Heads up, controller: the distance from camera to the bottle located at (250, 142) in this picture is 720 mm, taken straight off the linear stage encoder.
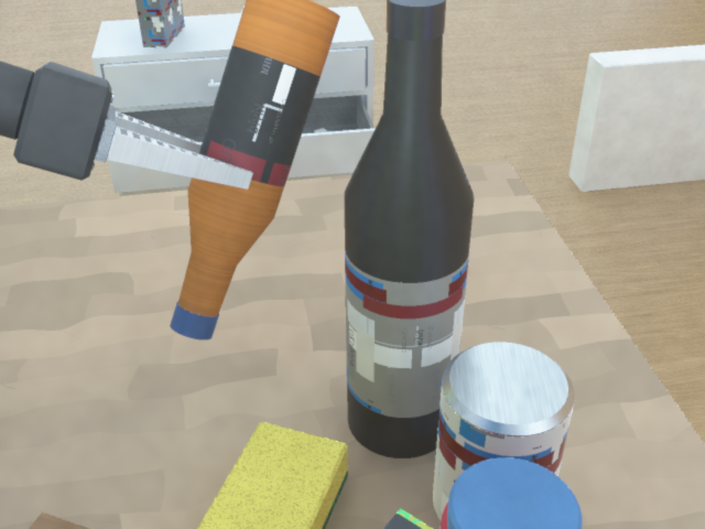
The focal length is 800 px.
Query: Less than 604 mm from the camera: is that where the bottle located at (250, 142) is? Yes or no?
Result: no
